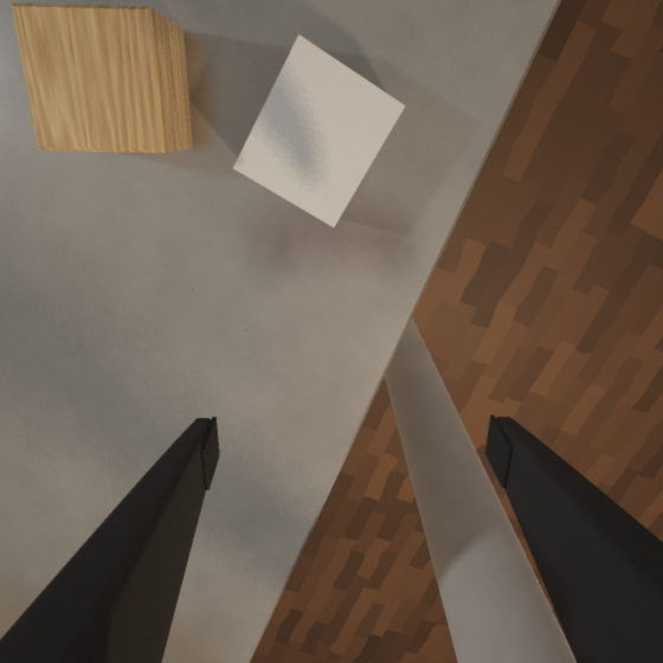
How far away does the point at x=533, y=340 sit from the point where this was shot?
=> 123.4cm
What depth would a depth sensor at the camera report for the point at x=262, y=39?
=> 19.9cm
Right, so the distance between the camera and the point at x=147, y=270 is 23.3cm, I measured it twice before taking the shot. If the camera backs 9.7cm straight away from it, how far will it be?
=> 33cm
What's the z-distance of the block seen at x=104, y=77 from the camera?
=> 16.4cm
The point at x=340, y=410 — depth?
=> 26.4cm
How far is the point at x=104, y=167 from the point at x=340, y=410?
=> 15.8cm
